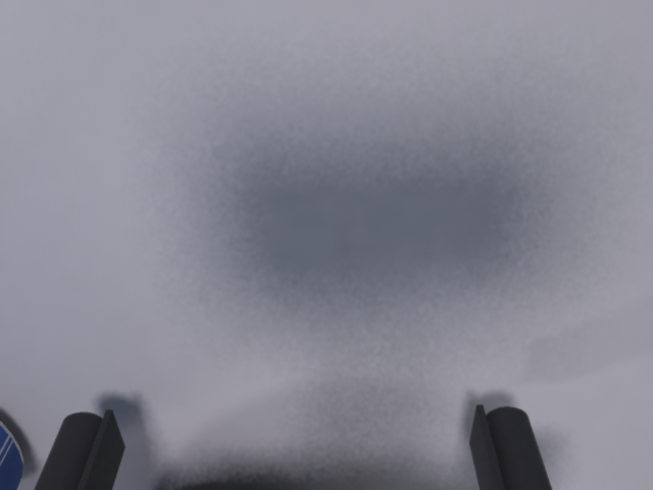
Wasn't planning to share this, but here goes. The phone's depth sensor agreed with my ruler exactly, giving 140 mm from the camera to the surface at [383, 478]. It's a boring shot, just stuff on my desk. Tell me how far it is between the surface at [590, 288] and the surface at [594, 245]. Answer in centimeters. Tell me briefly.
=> I get 0.9 centimetres.
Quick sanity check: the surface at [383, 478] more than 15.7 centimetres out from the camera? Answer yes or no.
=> no
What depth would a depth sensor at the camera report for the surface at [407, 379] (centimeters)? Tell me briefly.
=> The camera is 12 centimetres from the surface at [407, 379].
